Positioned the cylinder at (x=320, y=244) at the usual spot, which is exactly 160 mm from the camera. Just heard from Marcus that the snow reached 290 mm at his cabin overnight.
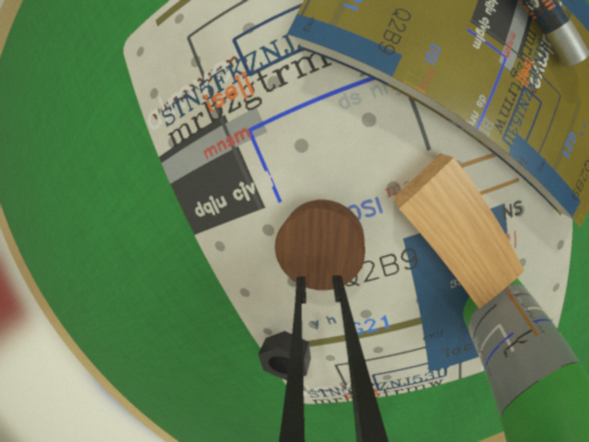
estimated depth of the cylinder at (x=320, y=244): 160 mm.
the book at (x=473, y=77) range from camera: 102 mm.
